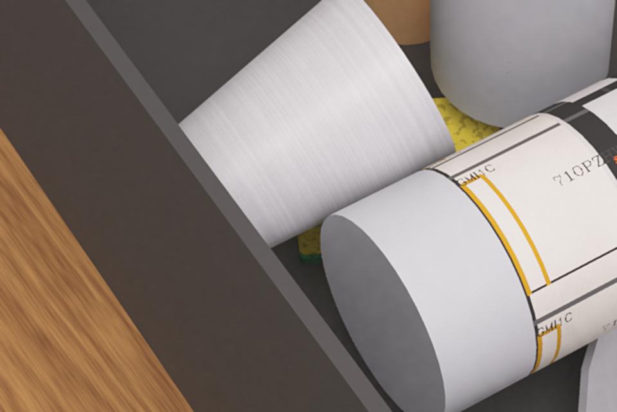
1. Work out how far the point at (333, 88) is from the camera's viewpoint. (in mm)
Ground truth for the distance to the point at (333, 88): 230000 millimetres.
I think there's been a mix-up: it looks like 847 millimetres, not 230000 millimetres.
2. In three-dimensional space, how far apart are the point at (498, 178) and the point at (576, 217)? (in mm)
approximately 32 millimetres
